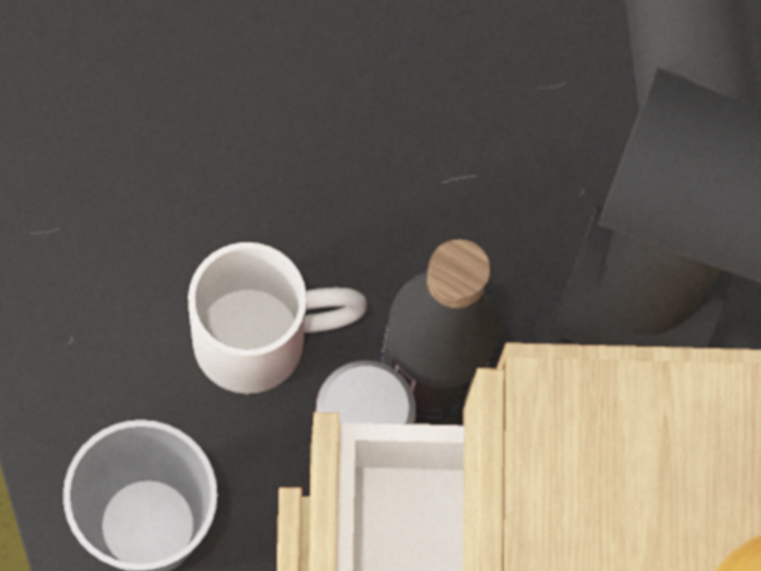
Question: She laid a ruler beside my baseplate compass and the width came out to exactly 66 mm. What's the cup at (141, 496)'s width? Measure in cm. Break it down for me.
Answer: Depth ≈ 128.8 cm
Edges: (73, 461), (206, 528)
Apparent size = sqrt((206 - 73)^2 + (528 - 461)^2) = 149 px
Focal length ≈ 2290 px
Actual size = depth * apparent size / focal length = 128.8 * 149 / 2290 = 8.4 cm
